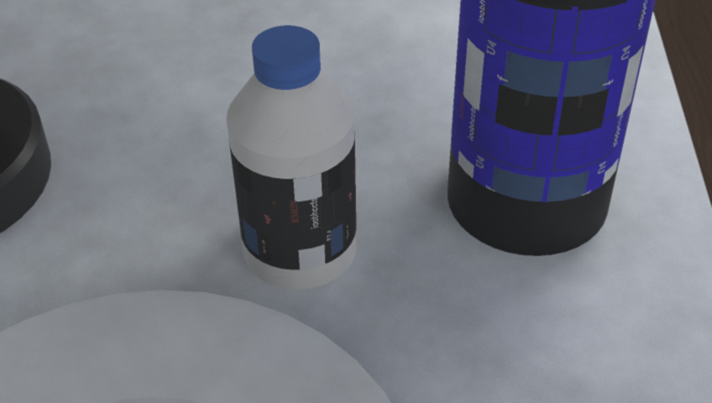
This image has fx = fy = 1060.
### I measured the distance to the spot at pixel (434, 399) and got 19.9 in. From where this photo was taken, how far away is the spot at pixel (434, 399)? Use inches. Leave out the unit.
19.9

